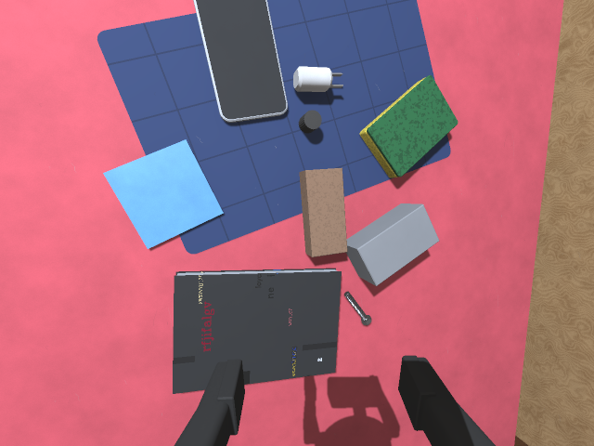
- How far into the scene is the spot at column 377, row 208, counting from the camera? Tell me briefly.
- Approximately 0.384 m.
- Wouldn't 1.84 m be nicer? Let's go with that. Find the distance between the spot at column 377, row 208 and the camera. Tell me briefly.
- Close to 0.384 m.
